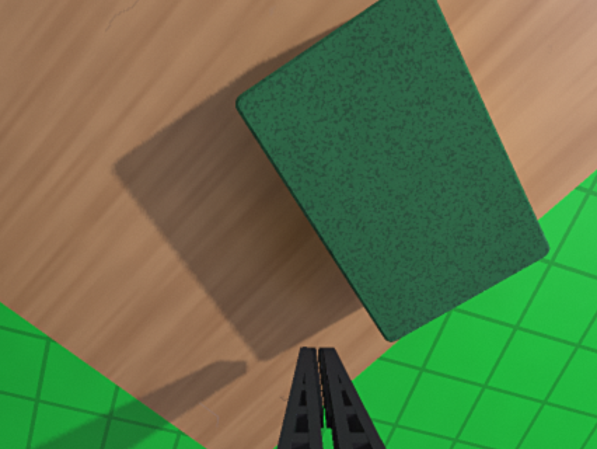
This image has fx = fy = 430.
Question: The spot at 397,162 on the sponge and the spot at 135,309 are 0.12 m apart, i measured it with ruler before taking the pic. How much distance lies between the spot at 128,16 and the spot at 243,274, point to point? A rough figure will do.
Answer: 0.1 m

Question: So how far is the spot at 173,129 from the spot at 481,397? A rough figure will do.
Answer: 0.18 m

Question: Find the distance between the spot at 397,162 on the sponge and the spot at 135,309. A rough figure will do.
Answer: 0.12 m

